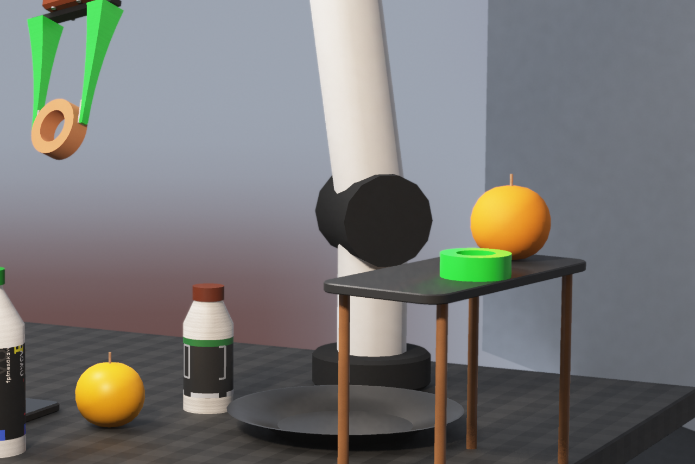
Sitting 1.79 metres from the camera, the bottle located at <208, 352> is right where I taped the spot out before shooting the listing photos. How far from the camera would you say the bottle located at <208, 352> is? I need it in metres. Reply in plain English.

Relative to the camera, the bottle located at <208, 352> sits at a depth of 1.79 metres.

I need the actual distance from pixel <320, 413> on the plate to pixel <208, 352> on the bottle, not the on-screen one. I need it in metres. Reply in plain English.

The straight-line distance between pixel <320, 413> on the plate and pixel <208, 352> on the bottle is 0.11 metres.

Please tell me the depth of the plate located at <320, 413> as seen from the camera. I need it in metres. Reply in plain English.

In camera coordinates, the plate located at <320, 413> has a depth of 1.79 metres.

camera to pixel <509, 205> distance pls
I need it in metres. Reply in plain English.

The distance between the lens and pixel <509, 205> is 1.59 metres.

